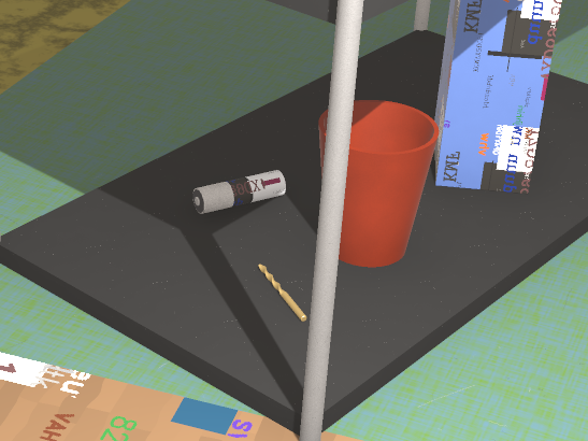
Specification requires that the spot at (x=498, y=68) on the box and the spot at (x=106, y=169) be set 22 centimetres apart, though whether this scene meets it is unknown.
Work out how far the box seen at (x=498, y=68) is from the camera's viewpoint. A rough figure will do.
97 centimetres.
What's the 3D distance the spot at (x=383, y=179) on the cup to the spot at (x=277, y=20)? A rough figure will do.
46 centimetres.
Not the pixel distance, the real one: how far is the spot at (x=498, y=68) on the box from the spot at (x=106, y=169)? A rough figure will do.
30 centimetres.
